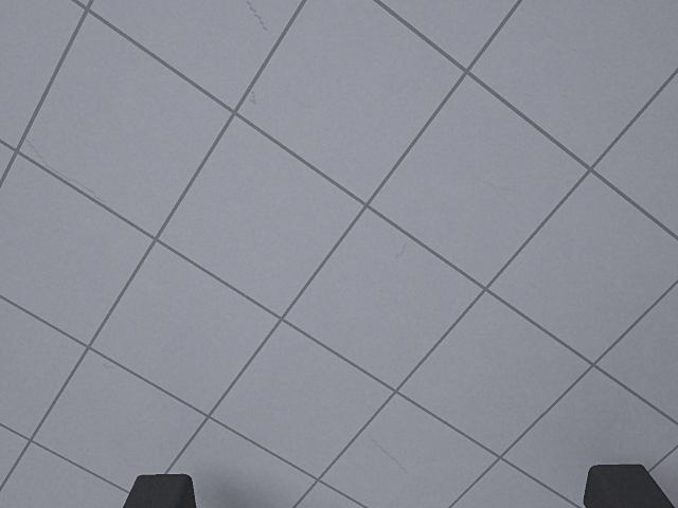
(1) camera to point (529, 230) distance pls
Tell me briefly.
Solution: Along the camera's viewing axis, point (529, 230) is 10.6 centimeters out.
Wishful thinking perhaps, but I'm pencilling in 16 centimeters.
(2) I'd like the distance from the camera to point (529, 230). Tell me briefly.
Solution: Measured from the camera, point (529, 230) is 10.6 centimeters away.
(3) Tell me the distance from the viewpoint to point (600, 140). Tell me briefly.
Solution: The camera is separated from point (600, 140) by 10 centimeters.
